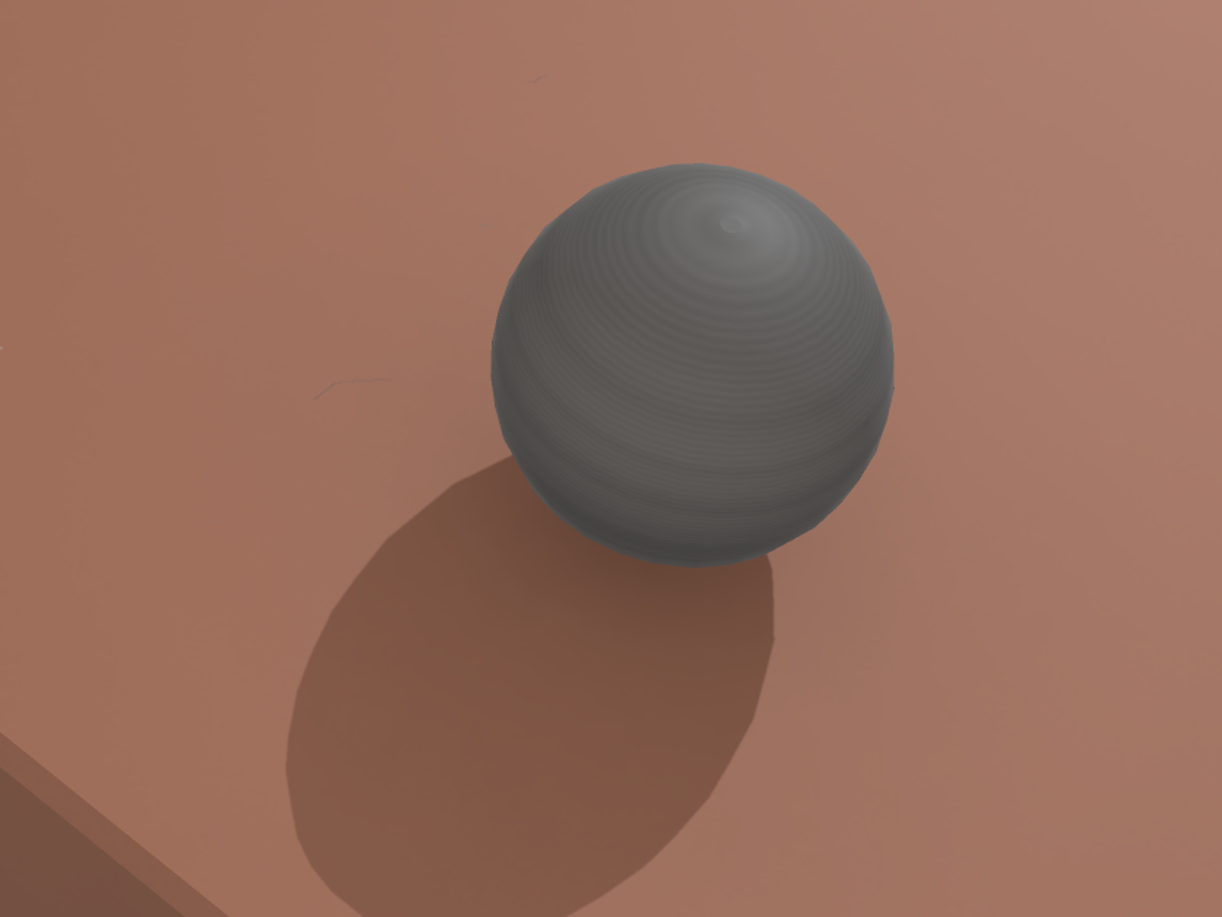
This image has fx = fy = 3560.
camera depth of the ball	357 millimeters
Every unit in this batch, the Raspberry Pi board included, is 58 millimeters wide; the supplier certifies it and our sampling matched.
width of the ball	42 millimeters
